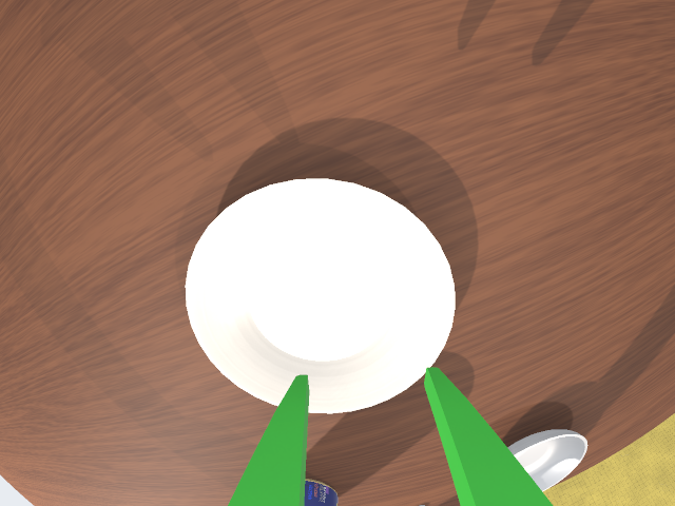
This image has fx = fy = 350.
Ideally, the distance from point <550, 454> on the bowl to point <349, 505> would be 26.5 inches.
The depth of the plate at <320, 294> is 7.7 inches.
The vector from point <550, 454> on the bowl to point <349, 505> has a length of 8.4 inches.
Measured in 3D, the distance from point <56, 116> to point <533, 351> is 14.3 inches.
